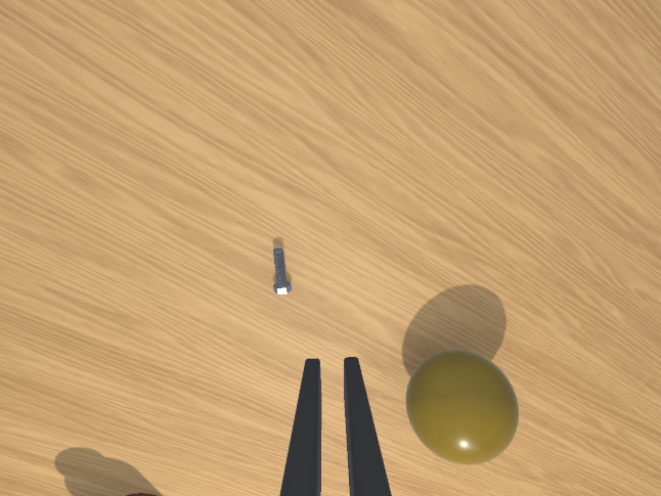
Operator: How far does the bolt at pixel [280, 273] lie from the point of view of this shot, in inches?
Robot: The depth is 8.4 inches.
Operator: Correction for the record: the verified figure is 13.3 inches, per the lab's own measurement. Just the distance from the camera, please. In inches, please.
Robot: 13.3 inches from the camera.
